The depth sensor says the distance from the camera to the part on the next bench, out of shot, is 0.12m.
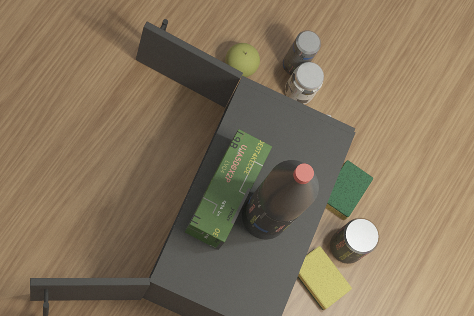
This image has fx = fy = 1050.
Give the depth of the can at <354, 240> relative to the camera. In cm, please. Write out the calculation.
Real size ≈ 7.1 cm
Endpoints: (344, 225), (364, 255)
Size in pixels = √((364 - 344)² + (255 - 225)²) = 36 px
Depth = focal length · real size / size in pixels = 1050 · 7.1 / 36 = 207.1 cm
